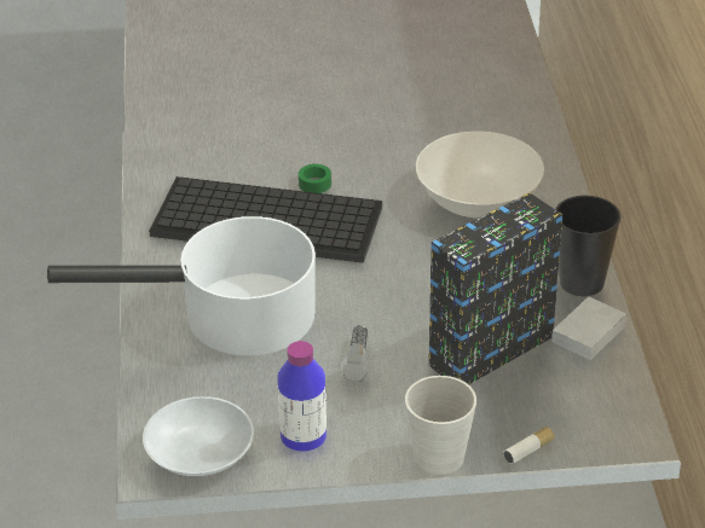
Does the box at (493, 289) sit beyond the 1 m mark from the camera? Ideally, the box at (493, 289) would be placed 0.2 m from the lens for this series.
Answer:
yes
